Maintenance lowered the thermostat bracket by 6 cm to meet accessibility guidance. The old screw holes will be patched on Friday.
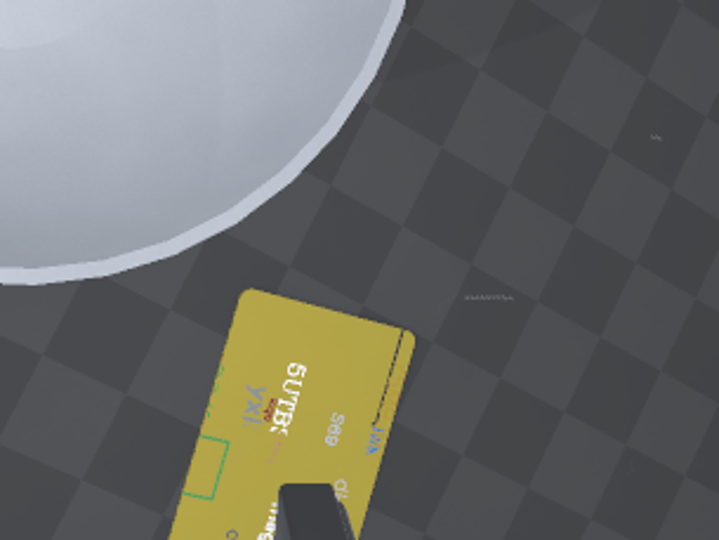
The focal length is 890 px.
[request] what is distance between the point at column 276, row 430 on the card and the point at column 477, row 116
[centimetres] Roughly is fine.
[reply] 10 cm
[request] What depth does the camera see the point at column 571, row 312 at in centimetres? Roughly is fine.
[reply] 29 cm
